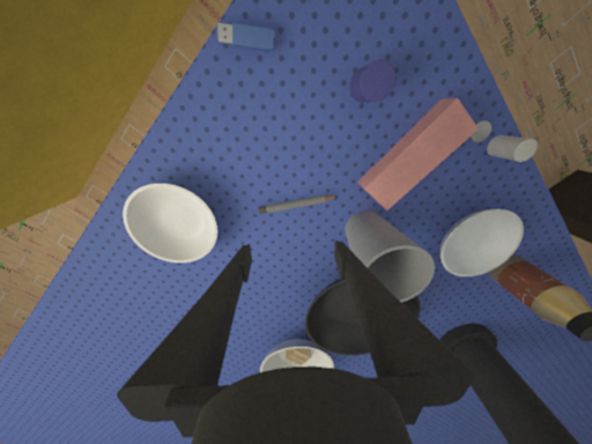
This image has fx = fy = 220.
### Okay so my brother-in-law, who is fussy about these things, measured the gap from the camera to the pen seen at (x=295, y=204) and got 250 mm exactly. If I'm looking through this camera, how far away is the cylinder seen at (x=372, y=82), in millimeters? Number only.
177

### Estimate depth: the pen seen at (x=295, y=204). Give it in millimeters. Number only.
250

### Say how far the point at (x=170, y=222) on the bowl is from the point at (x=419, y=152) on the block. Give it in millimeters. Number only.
279

